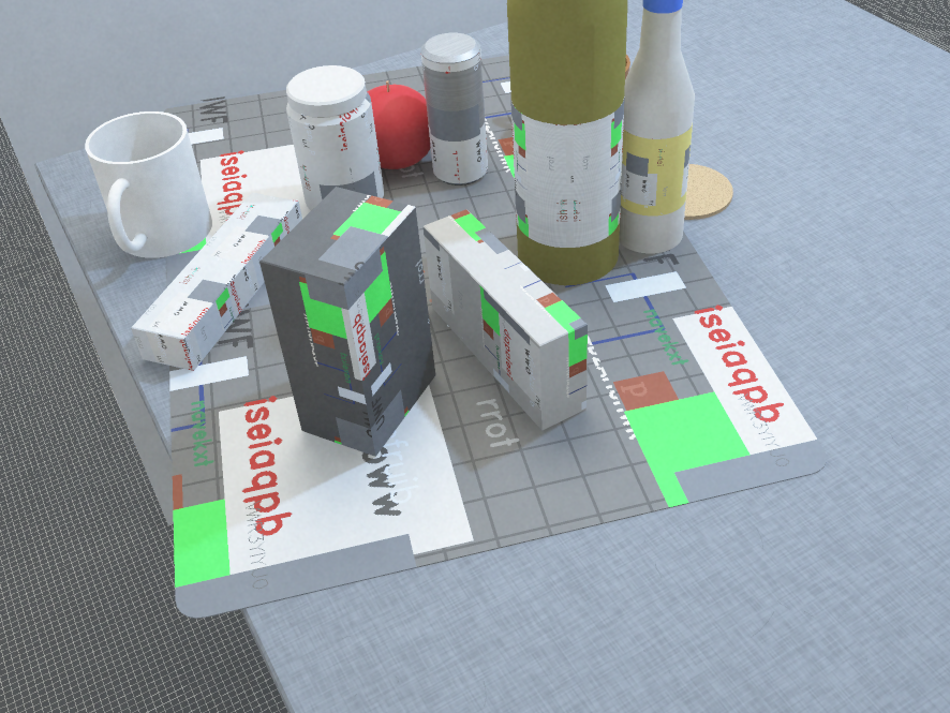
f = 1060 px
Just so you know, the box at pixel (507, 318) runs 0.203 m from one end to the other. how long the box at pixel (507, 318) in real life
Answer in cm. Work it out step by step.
True span ≈ 20.3 cm (given)
No estimate is needed, so the answer is 20.3 cm.
